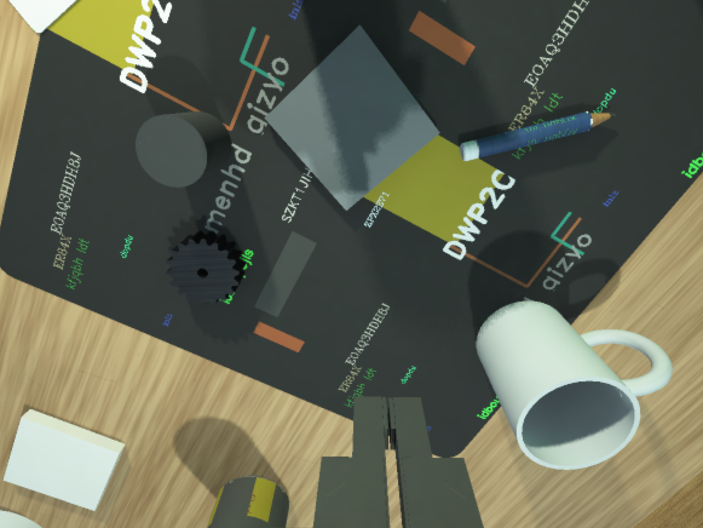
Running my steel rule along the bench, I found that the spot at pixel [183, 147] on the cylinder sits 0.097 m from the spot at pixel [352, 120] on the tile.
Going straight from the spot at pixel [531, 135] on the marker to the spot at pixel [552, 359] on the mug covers 0.133 m.
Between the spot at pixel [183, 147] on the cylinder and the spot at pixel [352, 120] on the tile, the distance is 0.097 m.
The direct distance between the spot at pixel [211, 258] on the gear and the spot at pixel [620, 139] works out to 0.273 m.
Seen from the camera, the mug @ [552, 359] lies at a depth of 0.233 m.
